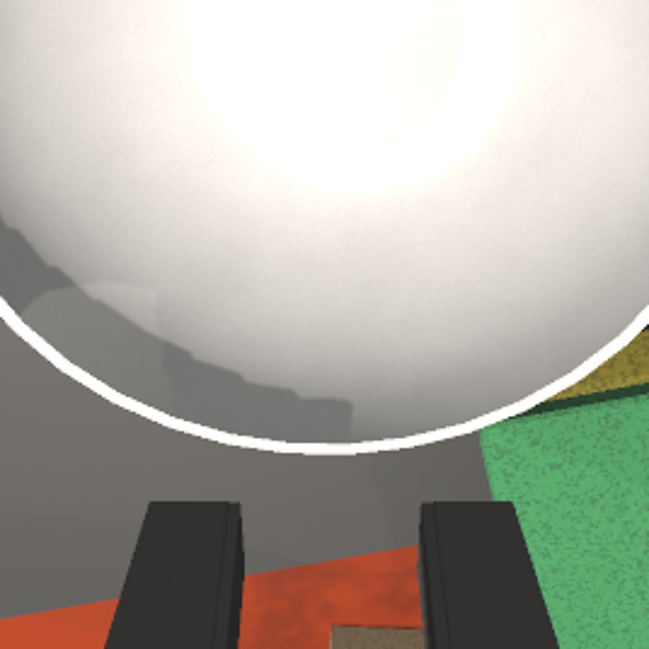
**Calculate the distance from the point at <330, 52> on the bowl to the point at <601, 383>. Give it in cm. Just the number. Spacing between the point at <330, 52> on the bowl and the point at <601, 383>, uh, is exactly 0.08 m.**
8

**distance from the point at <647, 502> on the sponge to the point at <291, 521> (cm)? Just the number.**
7.7

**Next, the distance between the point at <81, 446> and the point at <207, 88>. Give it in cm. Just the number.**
8.9

